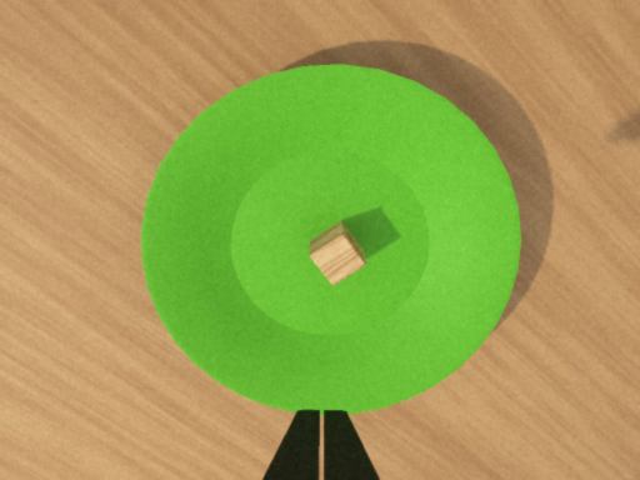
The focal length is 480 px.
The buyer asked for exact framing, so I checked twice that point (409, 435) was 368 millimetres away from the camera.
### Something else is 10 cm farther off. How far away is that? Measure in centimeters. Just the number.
46.8

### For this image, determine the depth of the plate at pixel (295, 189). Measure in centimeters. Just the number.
29.2

